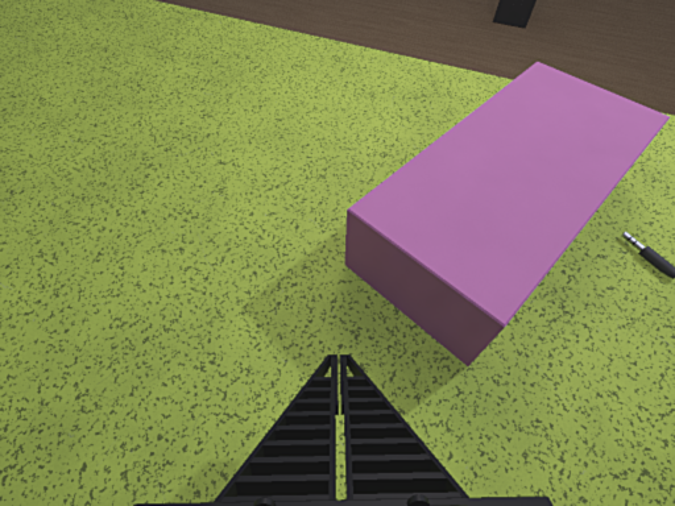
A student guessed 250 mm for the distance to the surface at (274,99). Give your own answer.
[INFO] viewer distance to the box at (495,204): 186 mm
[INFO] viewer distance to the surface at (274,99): 321 mm
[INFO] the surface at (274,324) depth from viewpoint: 205 mm
